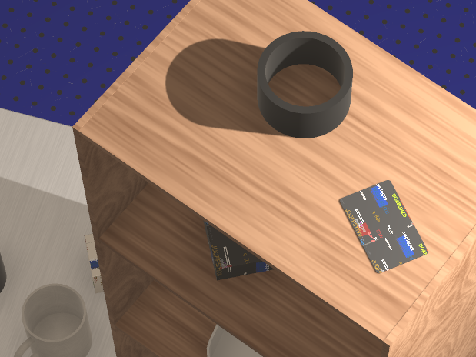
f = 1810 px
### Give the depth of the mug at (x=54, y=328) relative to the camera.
~2.41m

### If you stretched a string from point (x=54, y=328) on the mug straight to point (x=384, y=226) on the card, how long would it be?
~0.83m

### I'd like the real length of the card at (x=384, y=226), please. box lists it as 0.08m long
0.08m

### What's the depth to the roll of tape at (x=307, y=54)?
~1.7m

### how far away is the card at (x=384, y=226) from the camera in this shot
~1.65m

